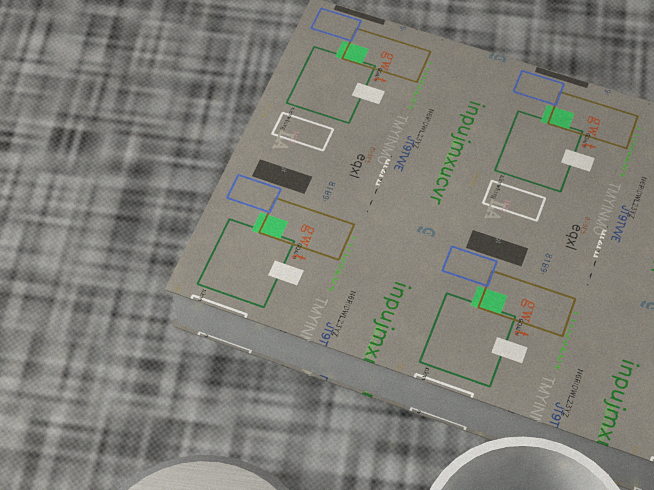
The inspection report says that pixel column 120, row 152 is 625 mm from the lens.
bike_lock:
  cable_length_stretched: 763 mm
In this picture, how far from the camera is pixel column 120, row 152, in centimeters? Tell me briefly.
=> 62.5 centimeters, going by the figure you gave.
